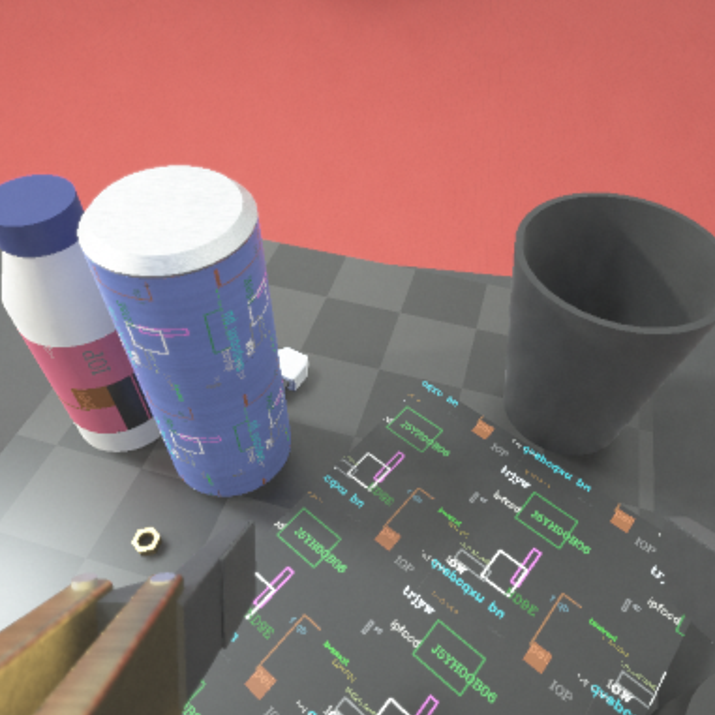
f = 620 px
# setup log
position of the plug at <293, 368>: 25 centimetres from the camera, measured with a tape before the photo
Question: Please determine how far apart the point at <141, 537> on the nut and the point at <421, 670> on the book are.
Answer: 10 centimetres

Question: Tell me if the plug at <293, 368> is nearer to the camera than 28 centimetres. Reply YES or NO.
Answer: YES.

